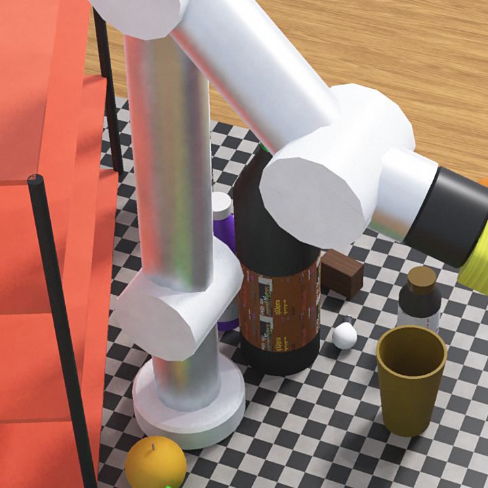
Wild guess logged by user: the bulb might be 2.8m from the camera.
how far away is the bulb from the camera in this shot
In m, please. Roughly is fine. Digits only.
1.6
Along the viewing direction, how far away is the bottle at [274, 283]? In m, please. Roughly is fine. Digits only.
1.5
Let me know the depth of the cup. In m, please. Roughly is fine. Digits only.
1.4
